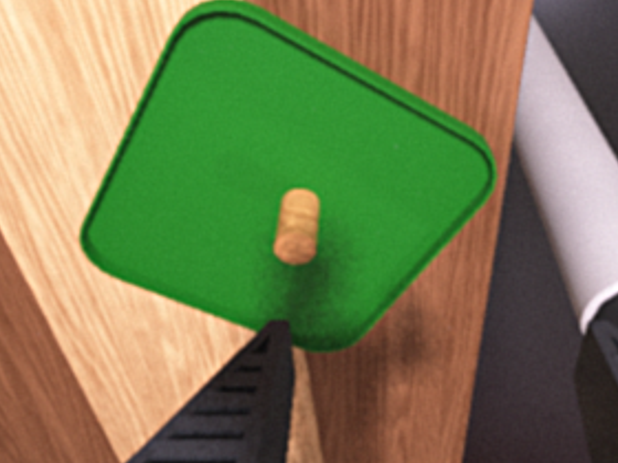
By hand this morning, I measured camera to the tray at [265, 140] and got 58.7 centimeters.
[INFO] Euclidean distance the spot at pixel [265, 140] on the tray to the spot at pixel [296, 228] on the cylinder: 8.6 centimeters
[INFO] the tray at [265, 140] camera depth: 58.7 centimeters
